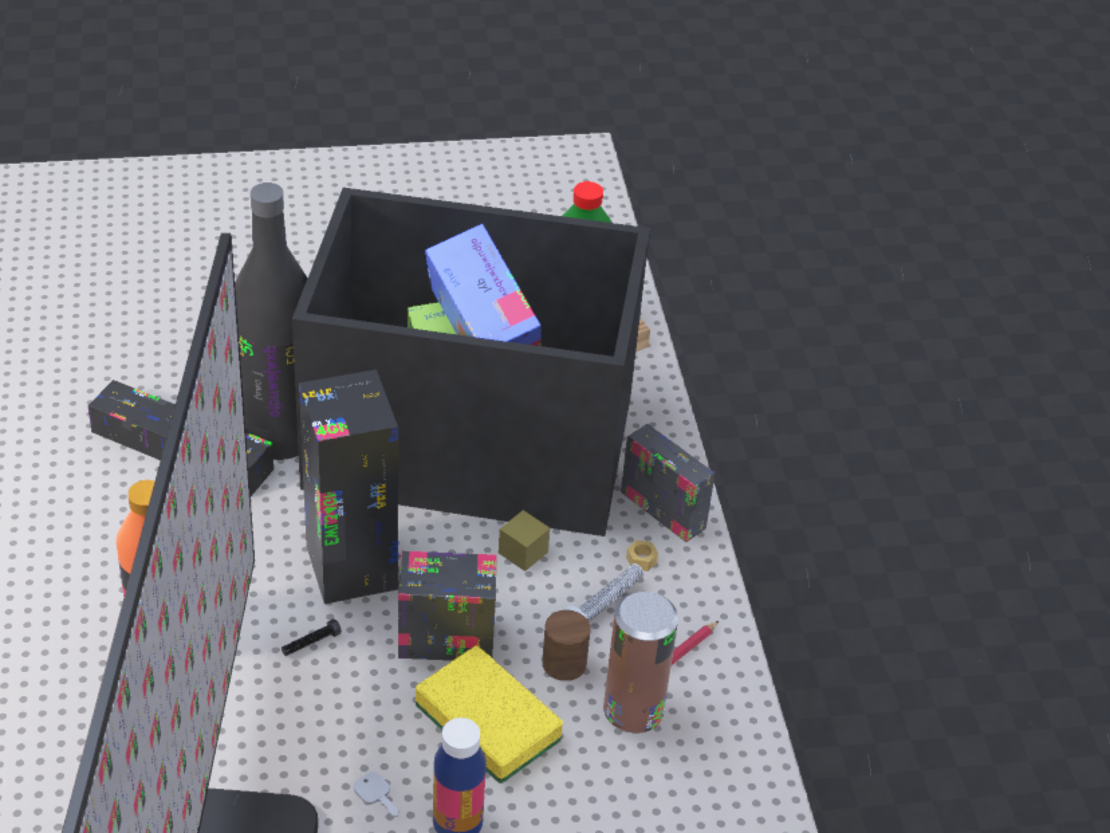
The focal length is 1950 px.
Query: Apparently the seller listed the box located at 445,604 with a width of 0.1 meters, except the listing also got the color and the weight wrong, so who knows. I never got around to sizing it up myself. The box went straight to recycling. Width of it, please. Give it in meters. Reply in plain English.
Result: The box located at 445,604: about 0.08 meters.
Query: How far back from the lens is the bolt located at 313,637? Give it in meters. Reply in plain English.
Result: 1.76 meters from the camera.
